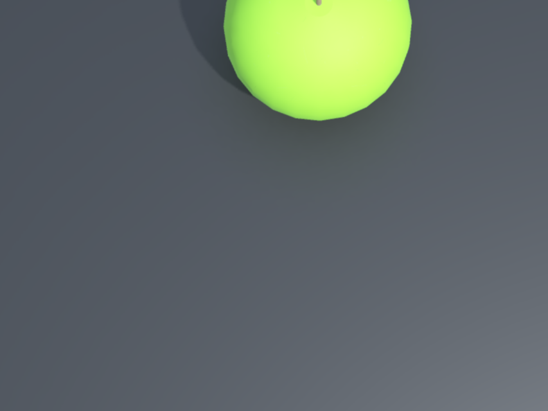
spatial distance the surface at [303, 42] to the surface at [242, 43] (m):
0.03
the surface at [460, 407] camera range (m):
0.826
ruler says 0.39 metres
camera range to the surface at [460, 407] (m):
0.39
